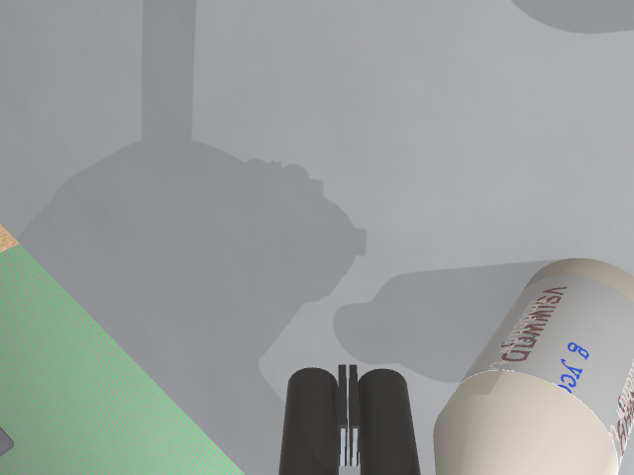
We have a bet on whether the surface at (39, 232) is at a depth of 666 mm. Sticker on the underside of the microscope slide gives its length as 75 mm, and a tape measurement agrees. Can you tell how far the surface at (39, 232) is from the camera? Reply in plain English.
Around 505 mm.
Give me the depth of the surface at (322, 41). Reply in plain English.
270 mm or so.
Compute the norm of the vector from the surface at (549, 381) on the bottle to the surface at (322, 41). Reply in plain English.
About 171 mm, straight-line.
